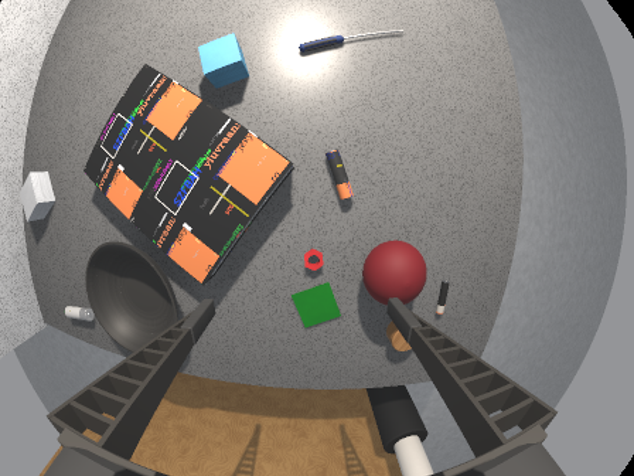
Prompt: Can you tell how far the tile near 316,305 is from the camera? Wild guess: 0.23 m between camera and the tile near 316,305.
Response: Roughly 0.27 m

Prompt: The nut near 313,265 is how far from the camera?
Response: Roughly 0.257 m

